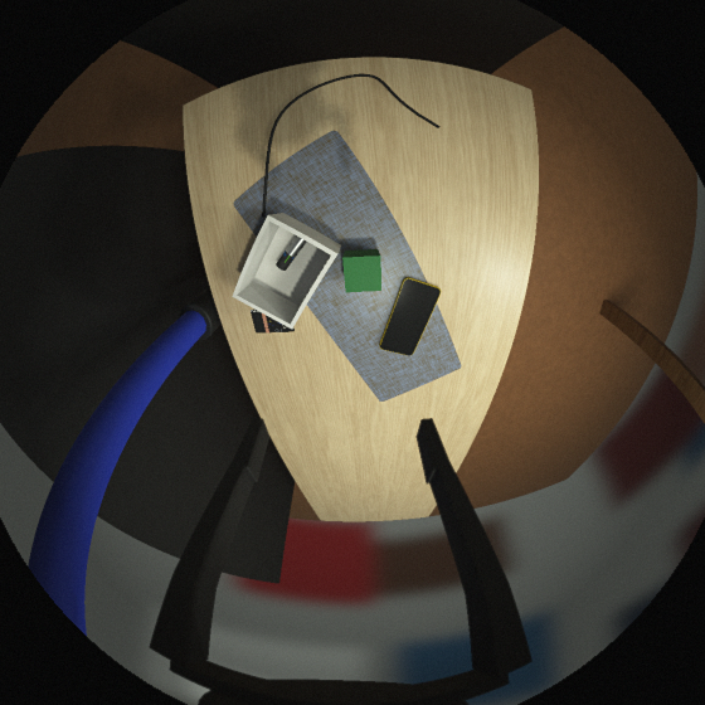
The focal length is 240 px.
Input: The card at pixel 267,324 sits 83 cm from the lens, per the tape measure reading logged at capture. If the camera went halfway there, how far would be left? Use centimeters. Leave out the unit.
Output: 41.5
